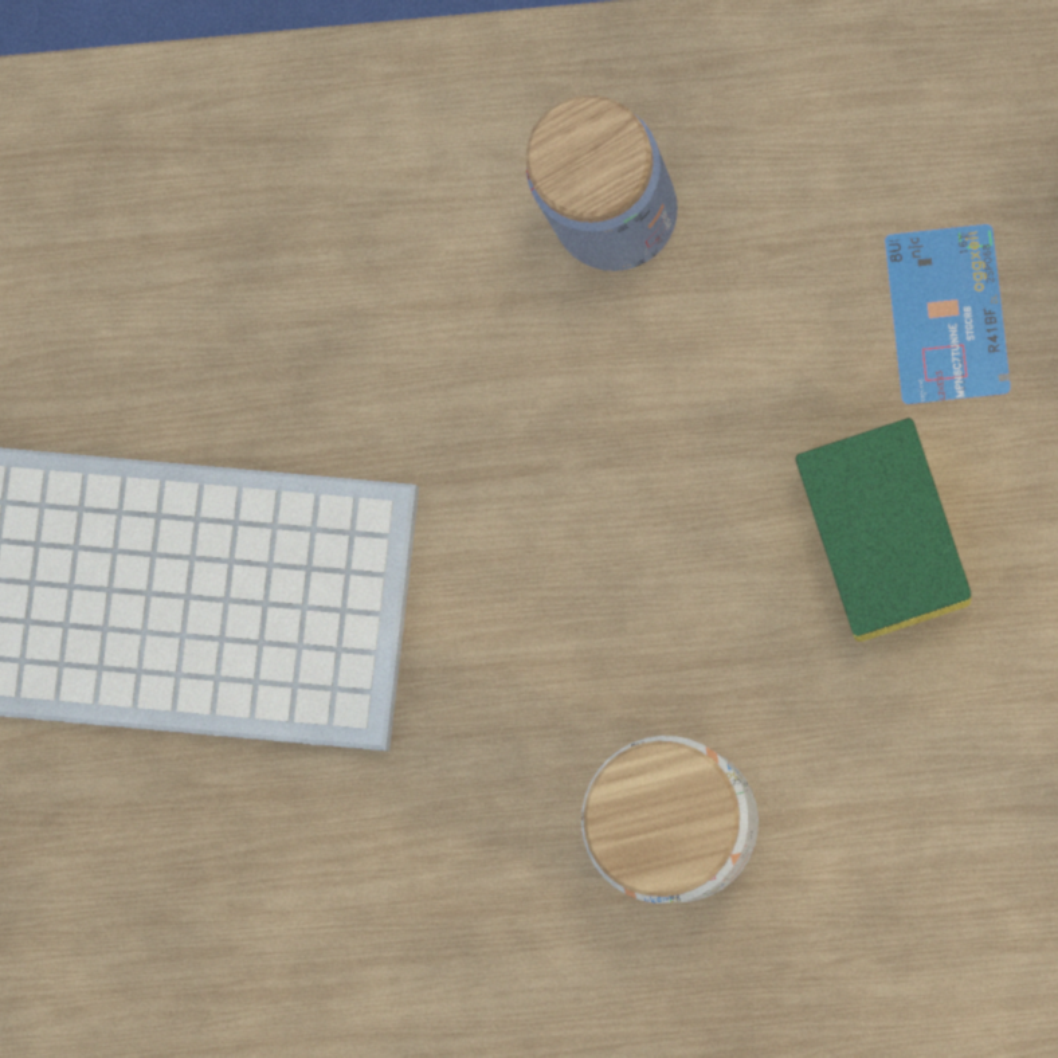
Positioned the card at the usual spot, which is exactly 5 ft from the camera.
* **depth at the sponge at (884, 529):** 5 ft
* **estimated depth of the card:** 5 ft
